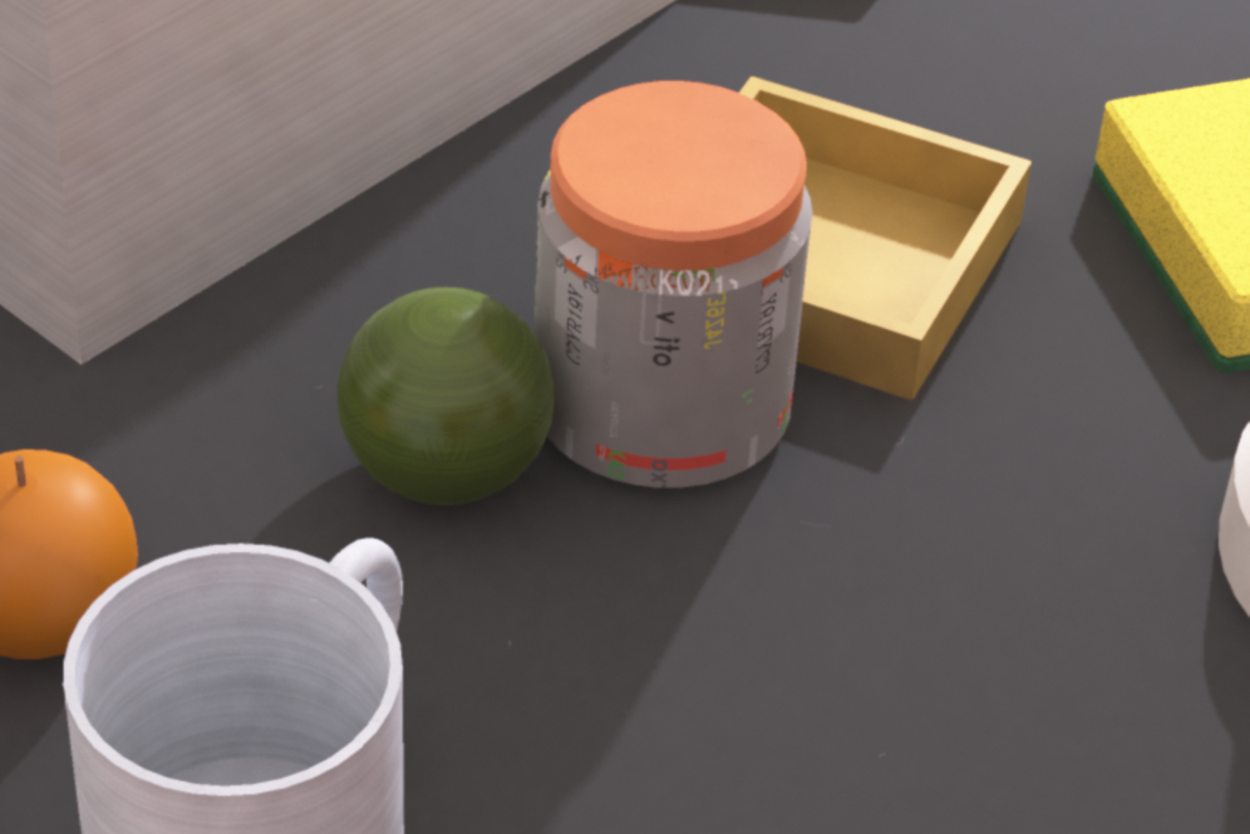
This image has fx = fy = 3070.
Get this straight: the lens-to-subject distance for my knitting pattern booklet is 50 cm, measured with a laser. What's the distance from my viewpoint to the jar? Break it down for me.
Real size ≈ 12.4 cm
Edges: (644, 486), (689, 83)
Apparent size = √((689 − 644)² + (486 − 83)²) = 406 px
Distance = focal length × real size / apparent size = 3070 × 12.4 / 406 = 93.8 cm
